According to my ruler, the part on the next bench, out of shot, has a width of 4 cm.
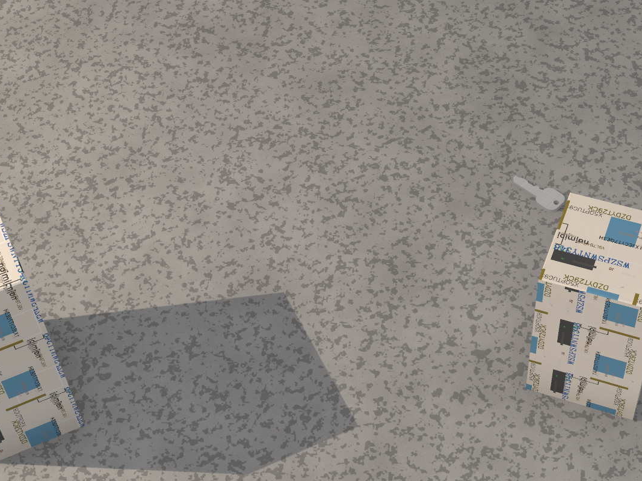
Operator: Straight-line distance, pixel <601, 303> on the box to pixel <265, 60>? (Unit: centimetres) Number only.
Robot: 42
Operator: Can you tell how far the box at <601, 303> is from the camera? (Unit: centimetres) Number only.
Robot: 77
